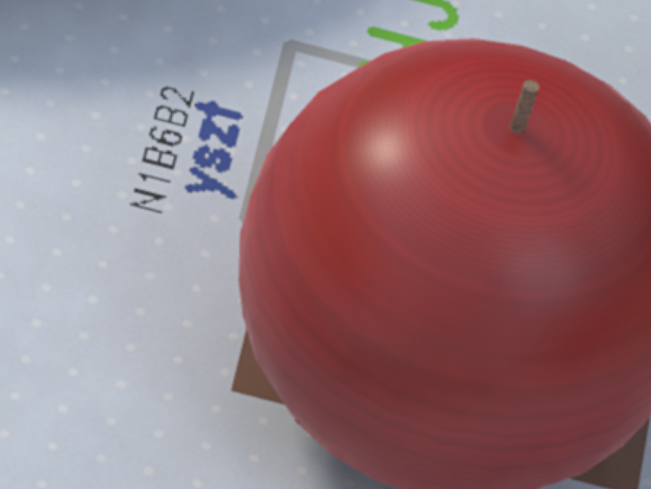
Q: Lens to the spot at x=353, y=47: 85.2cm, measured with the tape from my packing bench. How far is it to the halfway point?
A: 42.6cm
